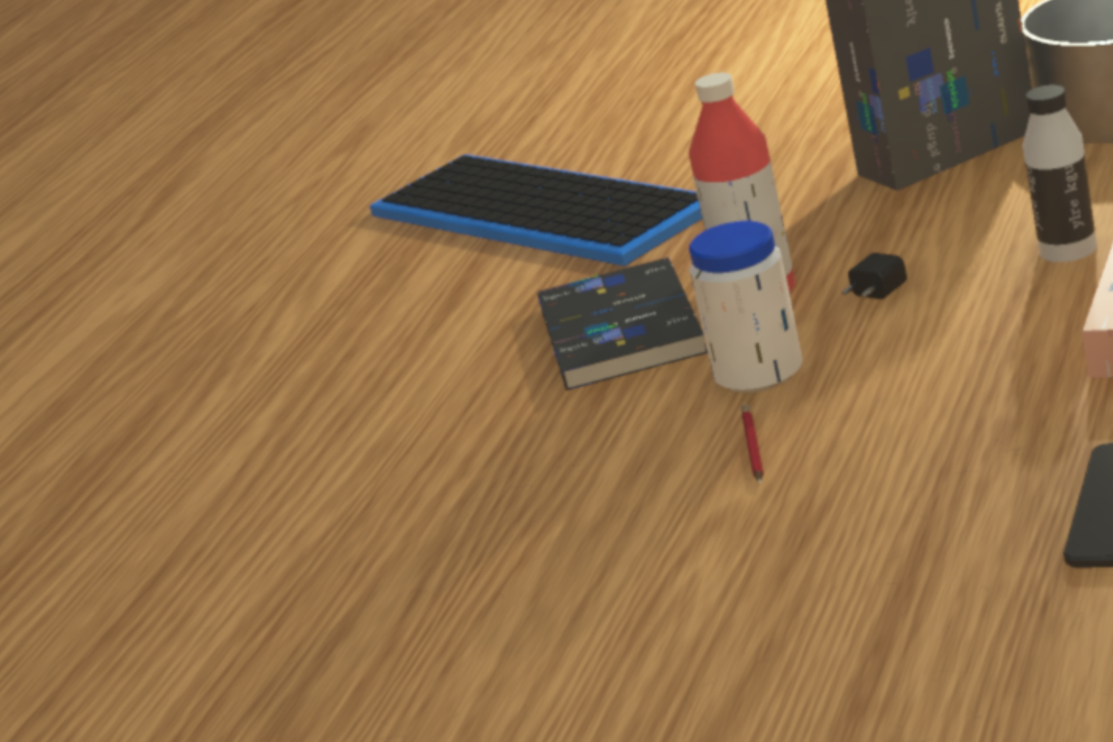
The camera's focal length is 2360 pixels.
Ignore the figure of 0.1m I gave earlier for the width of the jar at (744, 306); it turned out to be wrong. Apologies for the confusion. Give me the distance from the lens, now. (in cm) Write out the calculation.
True size ≈ 7.0 cm
Edge pixels: (700, 316), (789, 296)
Apparent size = √((789 - 700)² + (316 - 296)²) = 91 px
Distance = focal length × true size / apparent size = 2360 × 7.0 / 91 = 181.5 cm
